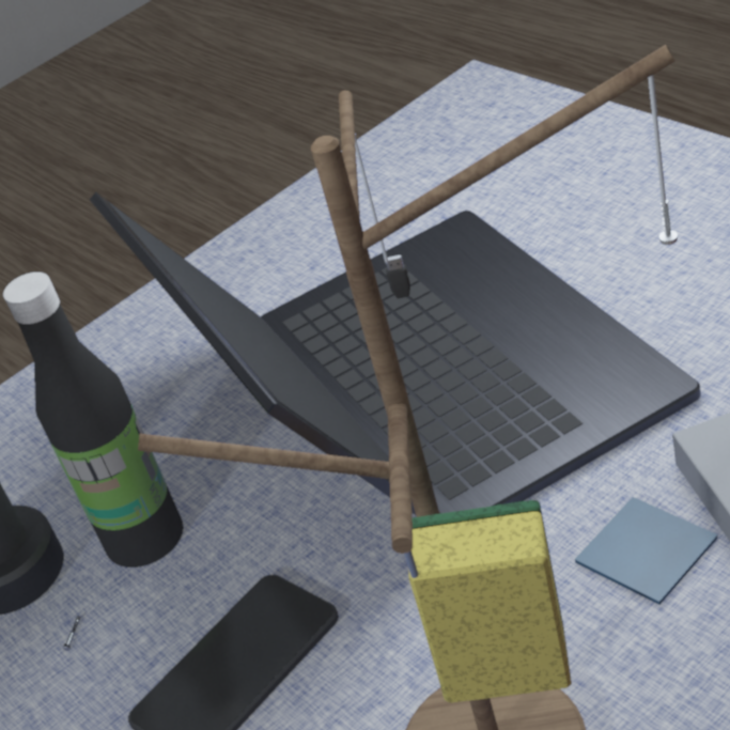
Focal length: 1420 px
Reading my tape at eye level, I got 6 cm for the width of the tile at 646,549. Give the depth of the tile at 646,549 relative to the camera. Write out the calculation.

Physical size ≈ 6.0 cm (your figure)
Endpoints: (604, 527), (690, 570)
Size in the image = √((690 - 604)² + (570 - 527)²) = 96 px
Distance = focal length × physical size / size in the image = 1420 × 6.0 / 96 = 88.8 cm
